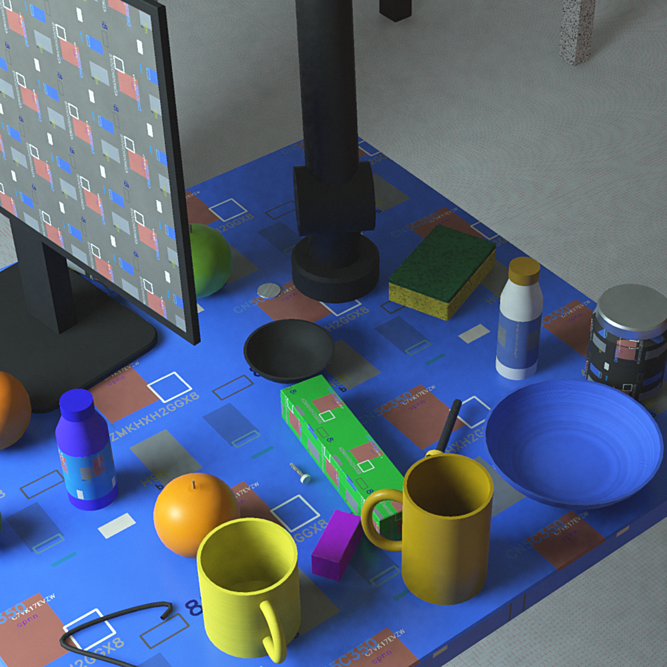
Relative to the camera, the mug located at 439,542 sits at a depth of 1.21 m.
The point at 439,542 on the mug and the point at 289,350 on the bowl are 0.37 m apart.
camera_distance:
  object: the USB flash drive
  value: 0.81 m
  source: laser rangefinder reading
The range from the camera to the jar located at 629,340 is 1.4 m.
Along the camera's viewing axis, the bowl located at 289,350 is 1.51 m out.
